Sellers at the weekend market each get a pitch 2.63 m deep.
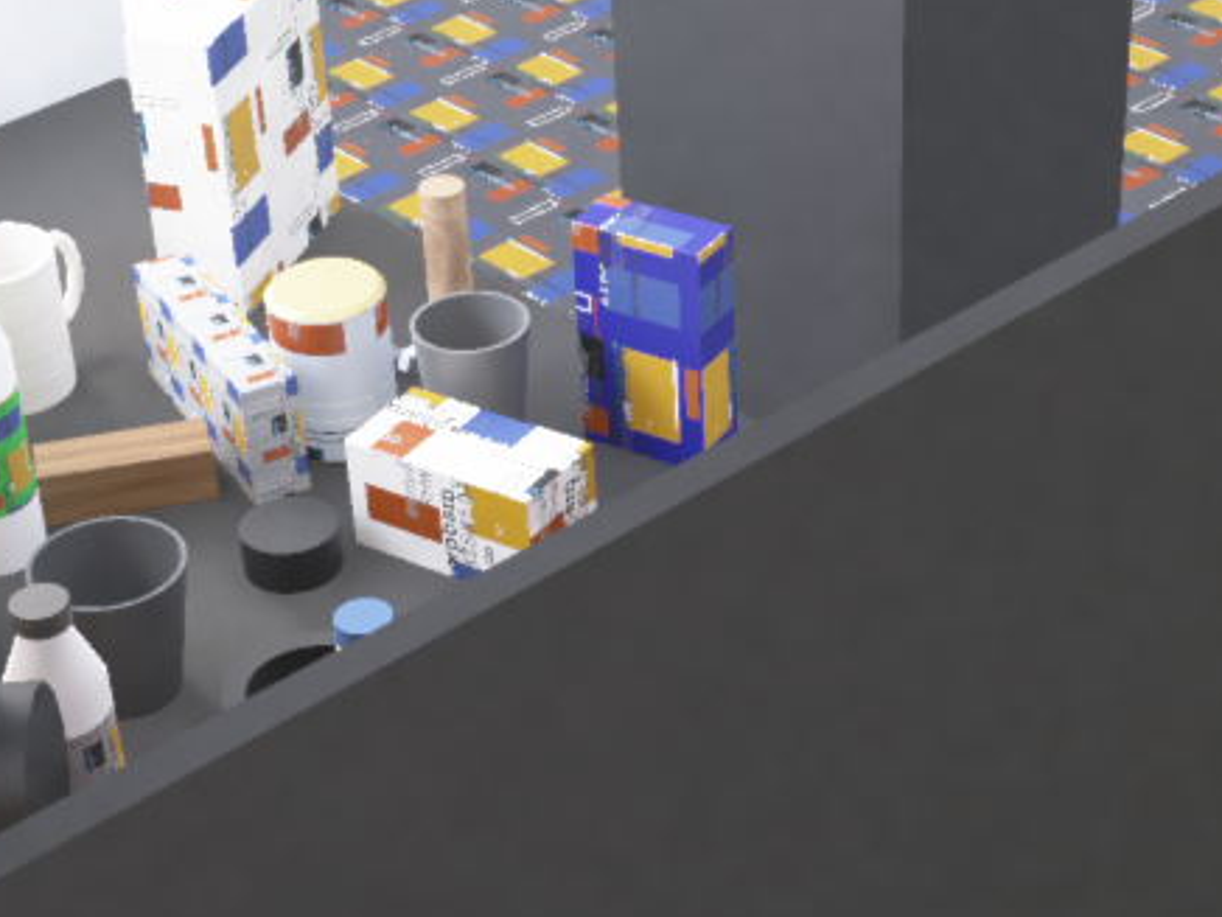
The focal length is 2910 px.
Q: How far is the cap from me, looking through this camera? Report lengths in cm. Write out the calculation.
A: Real span ≈ 5.9 cm
Edge pixels: (241, 552), (341, 538)
Span in pixels = √((341 - 241)² + (552 - 538)²) = 101 px
Depth = focal length × real span / span in pixels = 2910 × 5.9 / 101 = 170.0 cm
